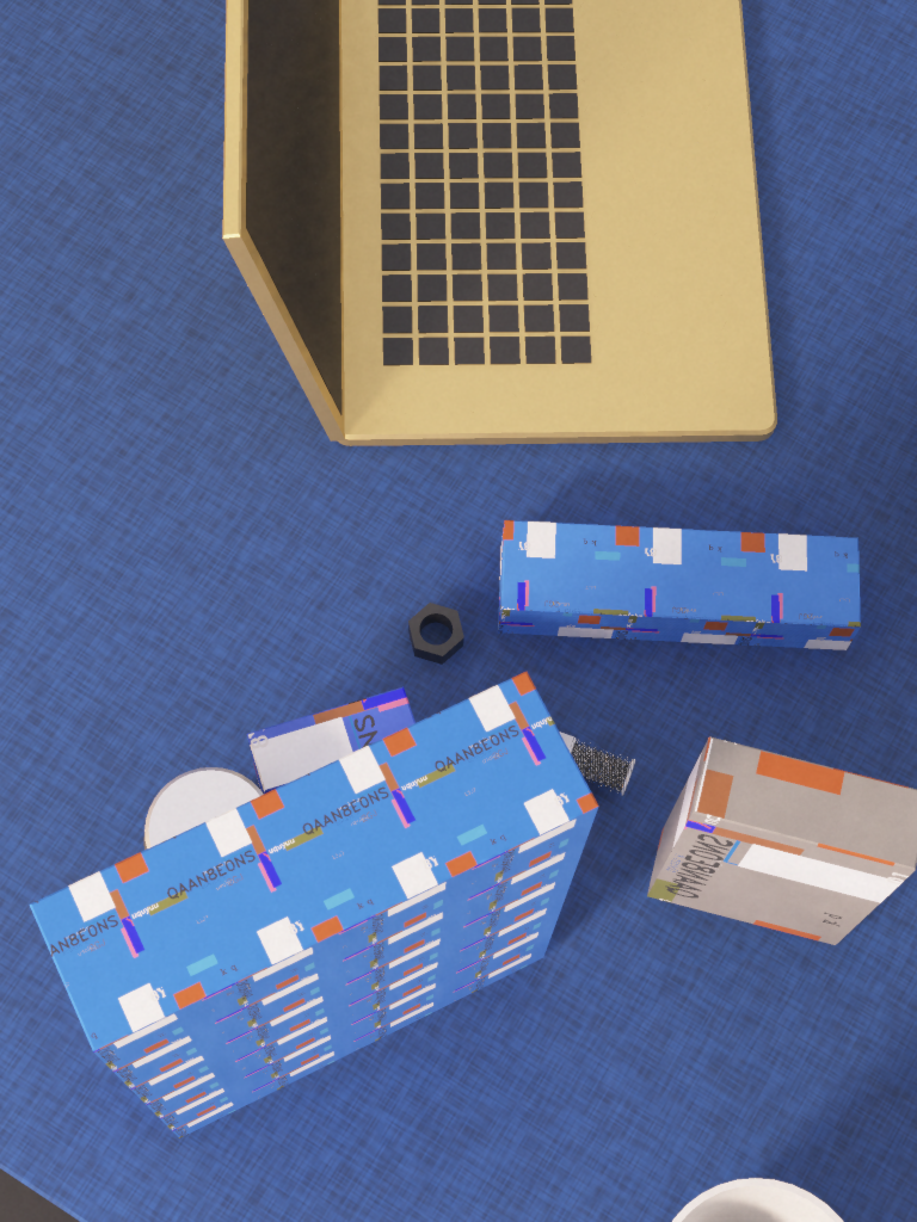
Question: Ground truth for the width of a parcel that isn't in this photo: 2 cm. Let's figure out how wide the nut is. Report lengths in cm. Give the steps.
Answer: Distance from the camera ≈ 104.2 cm
Edge pixels: (411, 639), (461, 627)
Apparent size = sqrt((461 - 411)^2 + (639 - 627)^2) = 51 px
Focal length ≈ 2060 px
Actual size = distance from the camera * apparent size / focal length = 104.2 * 51 / 2060 = 2.6 cm
